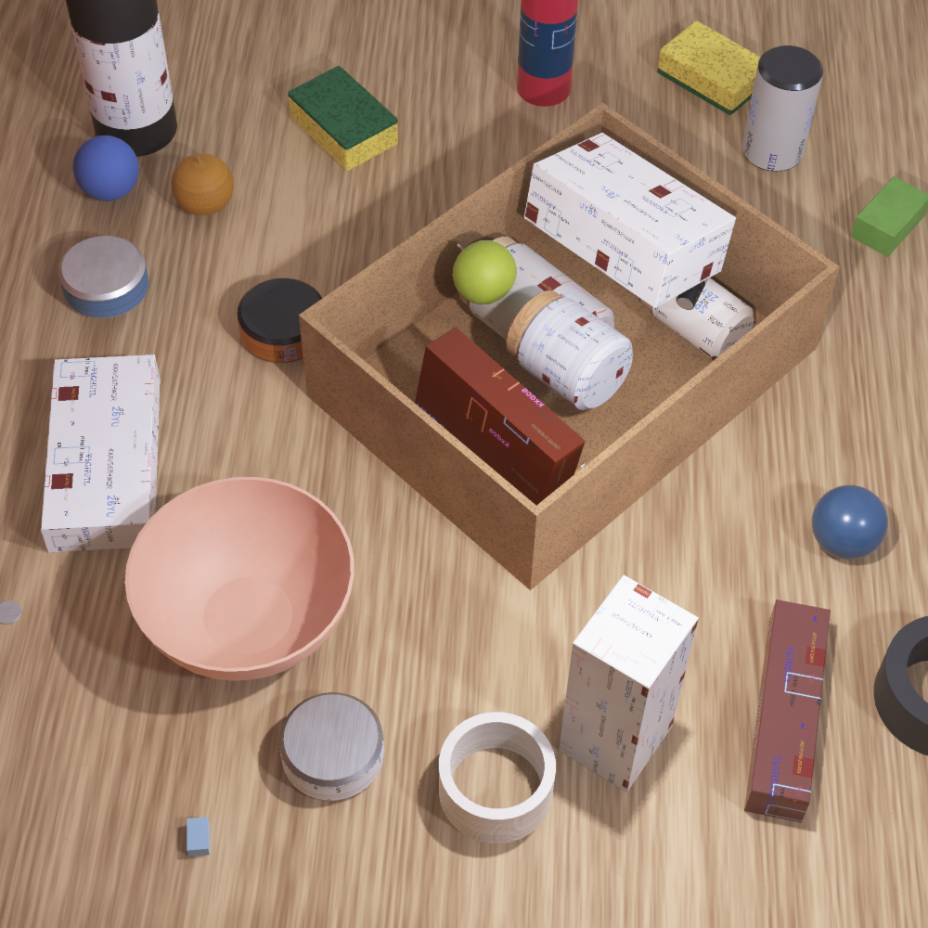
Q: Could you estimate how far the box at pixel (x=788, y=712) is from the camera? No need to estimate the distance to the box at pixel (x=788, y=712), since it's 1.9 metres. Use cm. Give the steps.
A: Distance = 190.0 cm (given)
Answer: 190.0 cm
